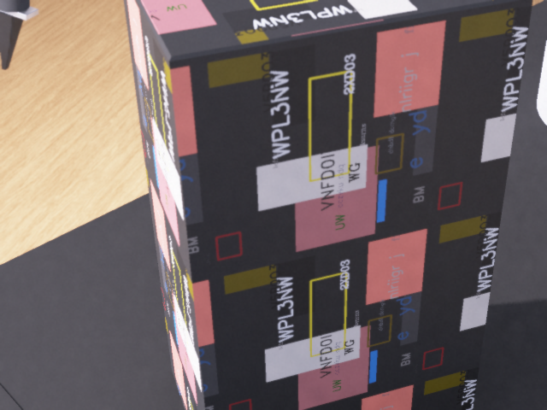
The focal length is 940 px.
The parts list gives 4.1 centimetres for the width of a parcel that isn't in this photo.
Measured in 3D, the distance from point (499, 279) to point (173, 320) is 14.7 centimetres.
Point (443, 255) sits 27.4 centimetres from the camera.
